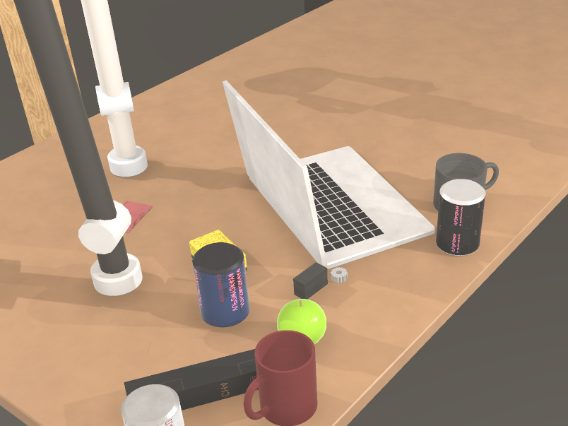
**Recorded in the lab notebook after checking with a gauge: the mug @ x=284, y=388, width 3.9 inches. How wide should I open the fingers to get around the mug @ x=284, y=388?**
3.9 inches, as you mentioned.

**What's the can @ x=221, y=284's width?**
3.6 inches wide.

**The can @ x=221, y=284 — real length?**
6.1 inches end to end.

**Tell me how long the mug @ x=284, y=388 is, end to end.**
It's 6.1 inches long.

